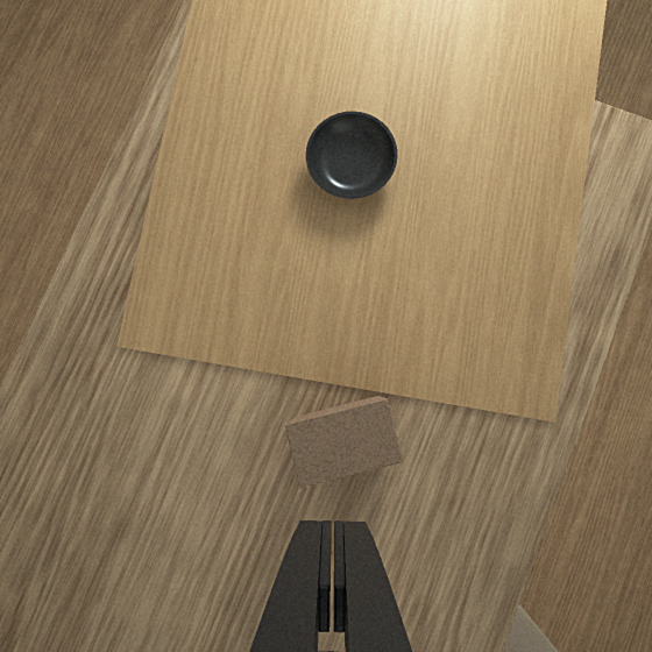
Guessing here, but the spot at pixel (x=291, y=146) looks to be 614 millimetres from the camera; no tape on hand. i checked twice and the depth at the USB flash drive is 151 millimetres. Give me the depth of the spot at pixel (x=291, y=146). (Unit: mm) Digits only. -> 518
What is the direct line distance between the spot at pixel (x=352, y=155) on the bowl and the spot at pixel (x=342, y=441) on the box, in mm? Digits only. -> 284
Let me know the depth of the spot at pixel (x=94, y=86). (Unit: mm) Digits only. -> 1502
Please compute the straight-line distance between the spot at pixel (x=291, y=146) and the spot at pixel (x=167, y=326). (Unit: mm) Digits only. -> 218
